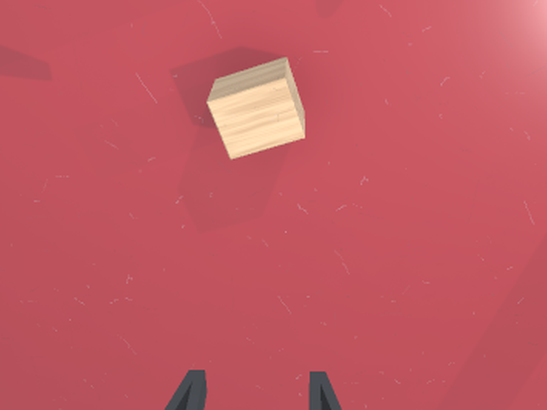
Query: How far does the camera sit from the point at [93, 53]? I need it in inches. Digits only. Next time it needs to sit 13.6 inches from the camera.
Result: 12.1
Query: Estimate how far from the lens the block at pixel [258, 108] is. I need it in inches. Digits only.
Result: 11.1
